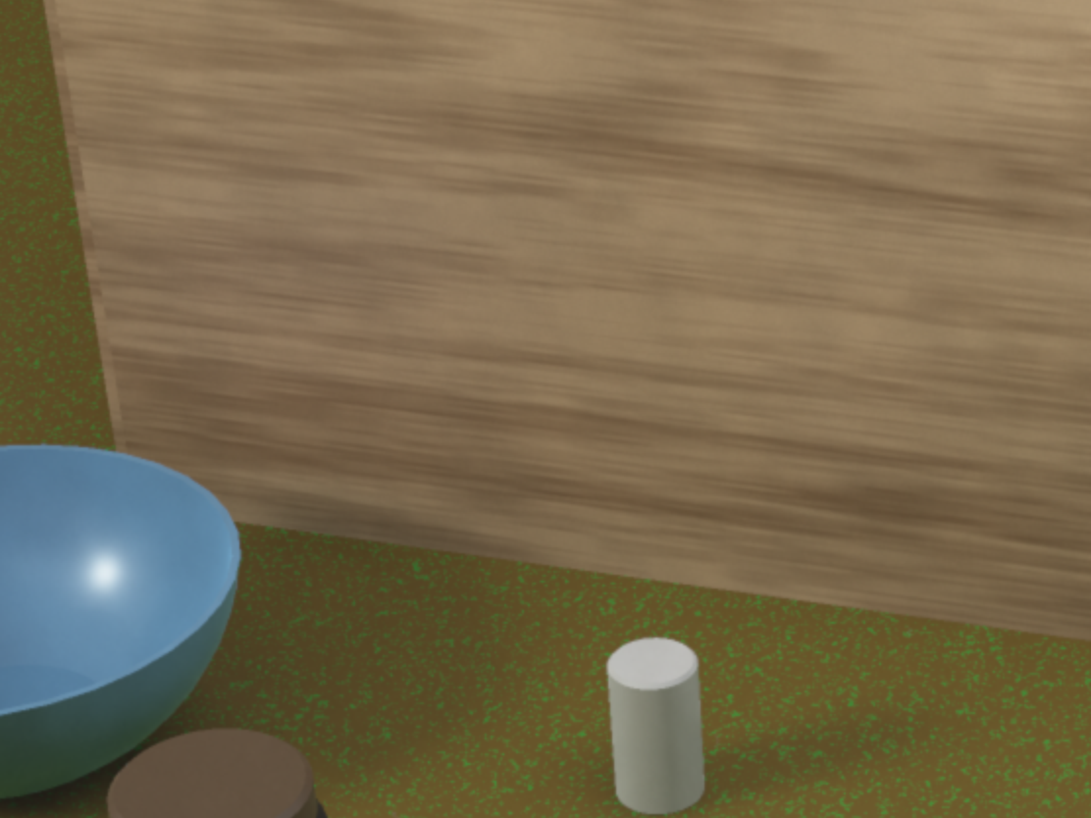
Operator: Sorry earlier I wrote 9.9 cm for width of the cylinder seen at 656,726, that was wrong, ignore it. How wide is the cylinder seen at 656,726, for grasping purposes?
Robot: 3 cm
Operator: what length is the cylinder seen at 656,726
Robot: 6.2 cm
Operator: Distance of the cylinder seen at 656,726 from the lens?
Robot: 117.5 cm
